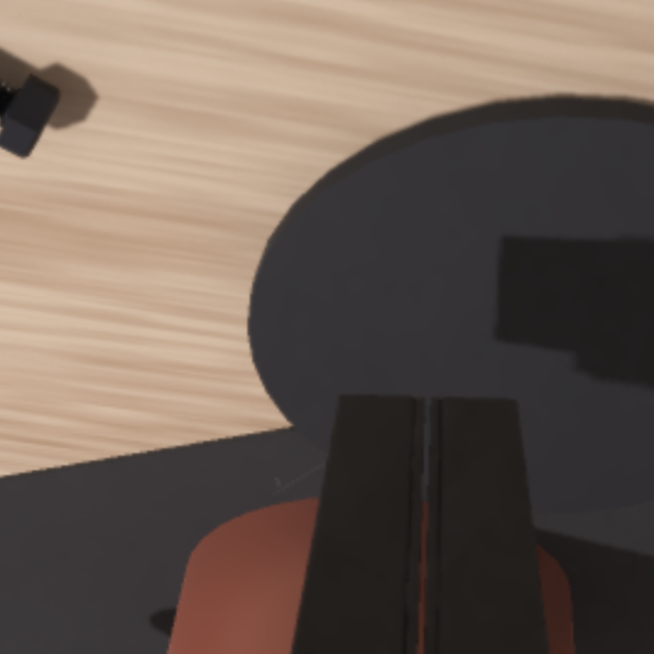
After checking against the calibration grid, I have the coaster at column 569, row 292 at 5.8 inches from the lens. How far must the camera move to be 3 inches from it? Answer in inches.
2.8 inches

